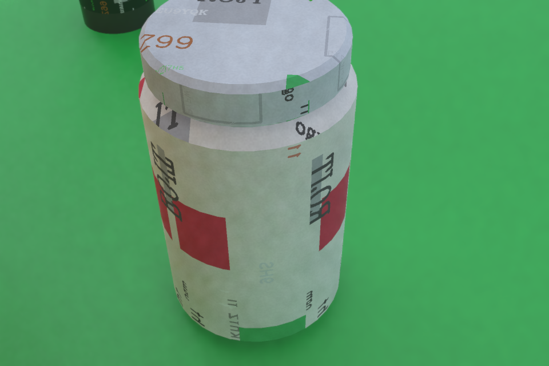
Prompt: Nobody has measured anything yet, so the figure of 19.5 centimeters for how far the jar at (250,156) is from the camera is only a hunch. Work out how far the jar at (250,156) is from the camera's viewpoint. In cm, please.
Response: 19

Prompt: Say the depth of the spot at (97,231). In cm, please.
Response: 30.8

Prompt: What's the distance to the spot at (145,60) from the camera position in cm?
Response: 19.1

